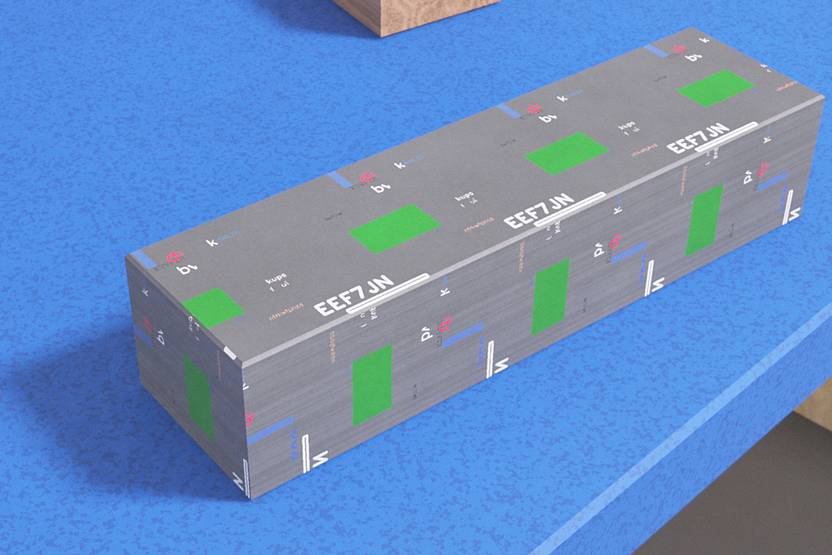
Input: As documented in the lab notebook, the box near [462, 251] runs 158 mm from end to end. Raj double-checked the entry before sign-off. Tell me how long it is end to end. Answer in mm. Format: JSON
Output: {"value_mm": 158}
